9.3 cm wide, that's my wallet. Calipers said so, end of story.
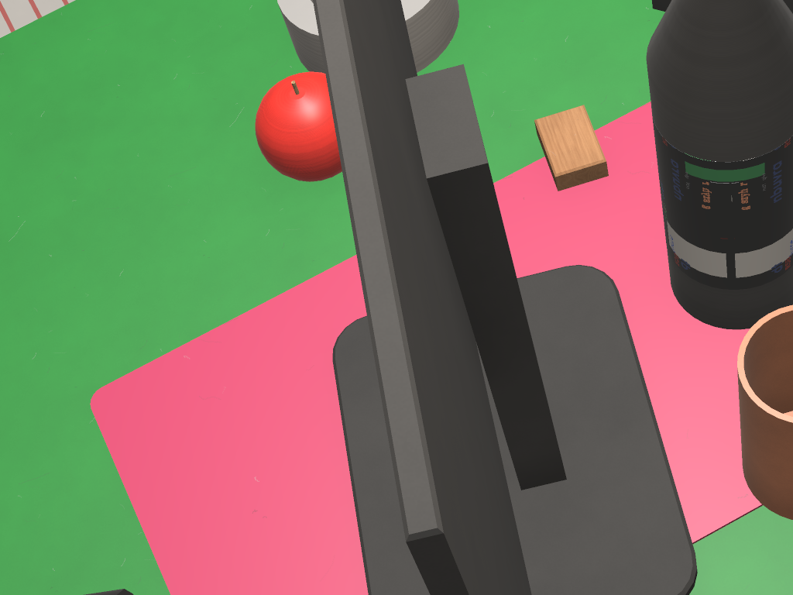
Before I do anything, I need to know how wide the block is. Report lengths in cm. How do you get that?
Depth ≈ 95.2 cm
Opposite edges: (545, 157), (596, 138)
Apparent size = √((596 - 545)² + (157 - 138)²) = 54 px
Focal length ≈ 1560 px
Real size = depth · apparent size / focal length = 95.2 · 54 / 1560 = 3.3 cm
